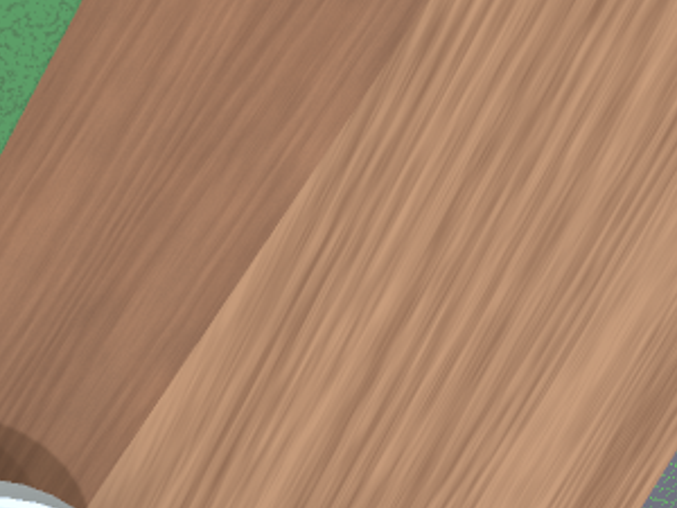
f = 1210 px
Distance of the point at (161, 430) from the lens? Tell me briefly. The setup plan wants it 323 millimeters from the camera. 368 millimeters, roughly.
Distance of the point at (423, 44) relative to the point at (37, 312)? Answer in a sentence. I'd say 129 millimeters.
